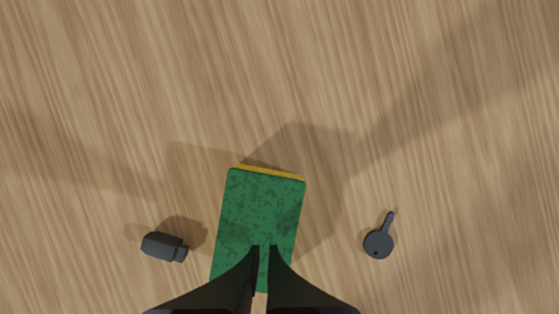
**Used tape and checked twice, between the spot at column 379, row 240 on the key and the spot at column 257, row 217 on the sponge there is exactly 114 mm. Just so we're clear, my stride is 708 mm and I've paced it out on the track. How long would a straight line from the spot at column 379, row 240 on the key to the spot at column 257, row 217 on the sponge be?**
114 mm

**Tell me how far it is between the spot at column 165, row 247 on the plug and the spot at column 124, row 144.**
98 mm

